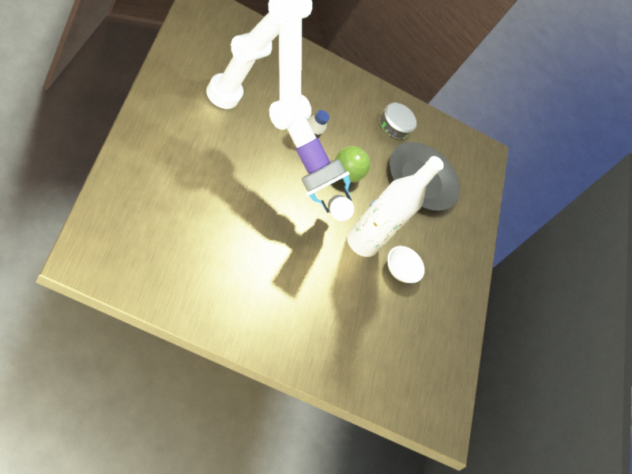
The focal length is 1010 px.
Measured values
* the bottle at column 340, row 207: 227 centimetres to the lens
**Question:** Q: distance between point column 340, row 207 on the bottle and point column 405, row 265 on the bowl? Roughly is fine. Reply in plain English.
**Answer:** 31 centimetres

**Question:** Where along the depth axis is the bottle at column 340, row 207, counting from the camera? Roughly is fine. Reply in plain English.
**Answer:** It's 227 centimetres away.

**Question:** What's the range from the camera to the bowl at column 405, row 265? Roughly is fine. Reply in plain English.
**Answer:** Depth: 250 centimetres.

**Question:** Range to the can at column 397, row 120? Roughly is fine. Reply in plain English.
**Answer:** 270 centimetres.

